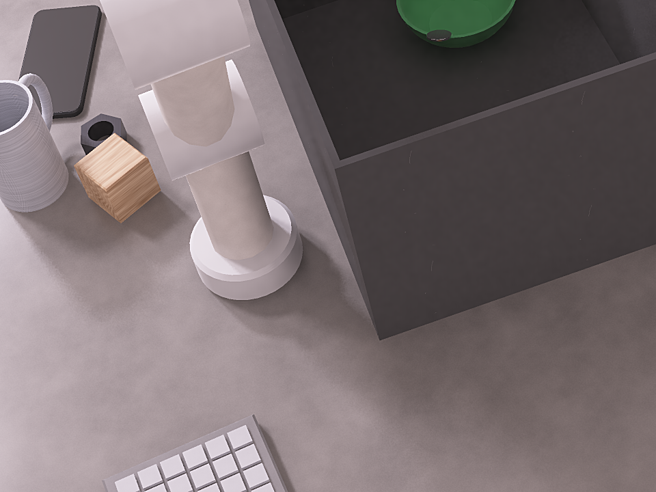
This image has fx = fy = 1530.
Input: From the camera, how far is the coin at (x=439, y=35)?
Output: 1.382 metres.
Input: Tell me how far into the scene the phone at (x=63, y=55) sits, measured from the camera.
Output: 1.51 metres.
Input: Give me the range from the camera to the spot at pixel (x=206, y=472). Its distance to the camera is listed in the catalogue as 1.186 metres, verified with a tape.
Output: 1.186 metres.
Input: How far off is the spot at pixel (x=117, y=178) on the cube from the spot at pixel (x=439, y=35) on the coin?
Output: 0.315 metres.
